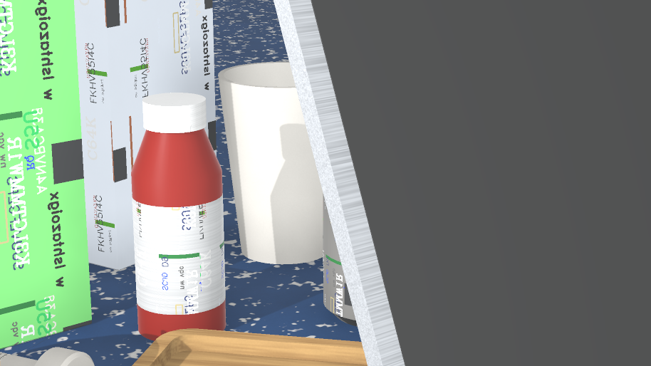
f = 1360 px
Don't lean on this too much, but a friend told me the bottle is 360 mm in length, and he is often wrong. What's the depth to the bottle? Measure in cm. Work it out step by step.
Real size: about 11.5 cm
Edges: (173, 92), (182, 328)
Size in pixels = sqrt((182 - 173)^2 + (328 - 92)^2) = 236 px
Depth = focal length * real size / size in pixels = 1360 * 11.5 / 236 = 66.3 cm
